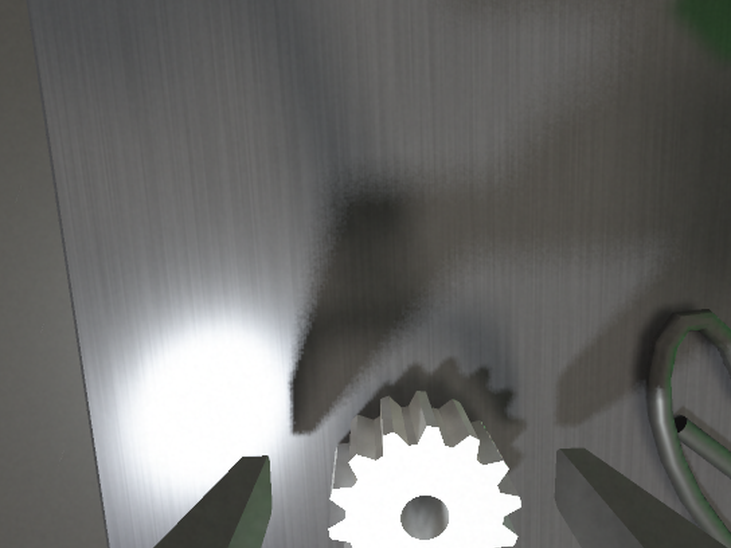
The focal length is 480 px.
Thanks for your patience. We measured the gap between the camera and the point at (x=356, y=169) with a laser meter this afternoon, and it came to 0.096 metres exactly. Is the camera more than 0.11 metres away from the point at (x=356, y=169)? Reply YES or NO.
NO

